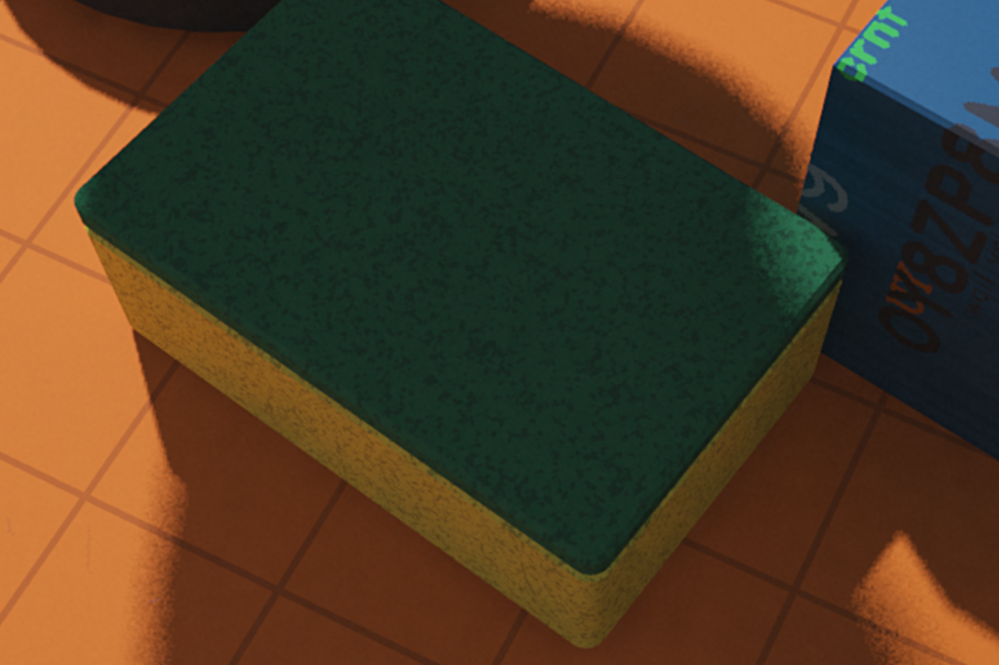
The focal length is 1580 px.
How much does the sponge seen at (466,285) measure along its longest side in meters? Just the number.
0.115
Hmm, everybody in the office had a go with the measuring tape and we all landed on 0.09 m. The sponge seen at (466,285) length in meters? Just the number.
0.09
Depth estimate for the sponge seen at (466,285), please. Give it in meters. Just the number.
0.2
